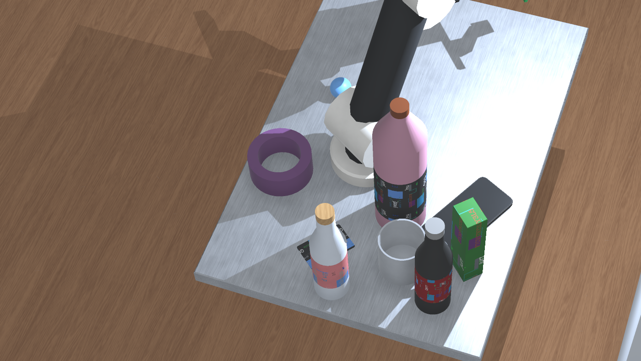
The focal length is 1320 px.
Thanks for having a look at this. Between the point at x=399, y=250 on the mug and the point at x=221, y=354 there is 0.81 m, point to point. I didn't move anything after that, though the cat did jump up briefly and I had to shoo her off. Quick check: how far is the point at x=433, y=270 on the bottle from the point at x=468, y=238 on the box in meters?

0.07 m

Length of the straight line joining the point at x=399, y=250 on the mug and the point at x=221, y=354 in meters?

0.81 m

